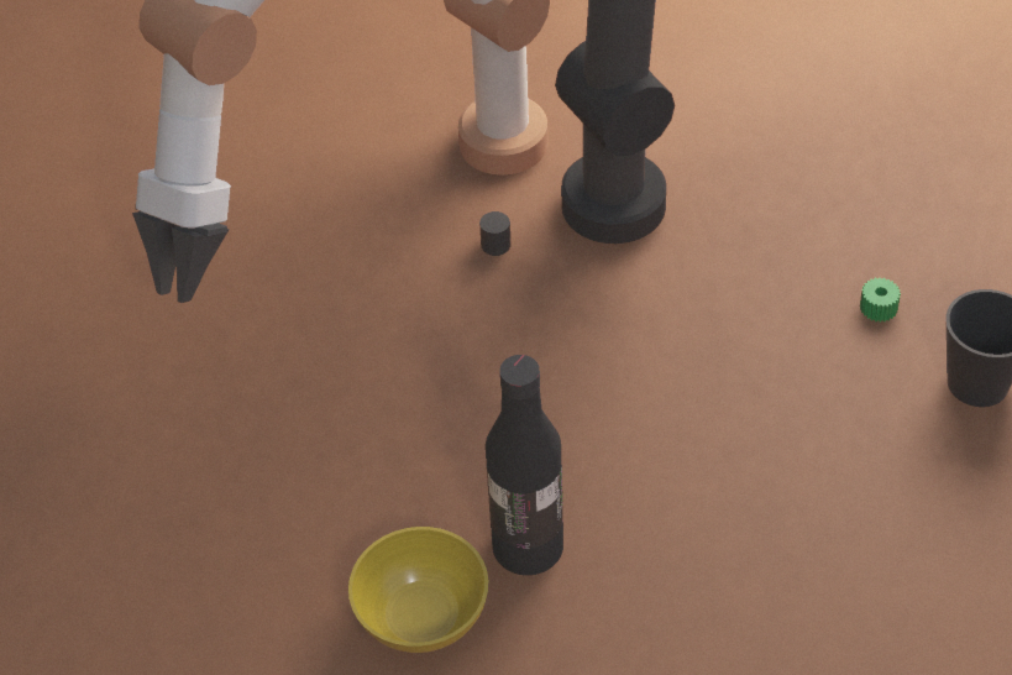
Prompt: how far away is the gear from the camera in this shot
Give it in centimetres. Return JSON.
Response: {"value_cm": 176}

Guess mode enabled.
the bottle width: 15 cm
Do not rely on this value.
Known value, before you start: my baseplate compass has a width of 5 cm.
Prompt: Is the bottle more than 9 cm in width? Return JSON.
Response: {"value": false}

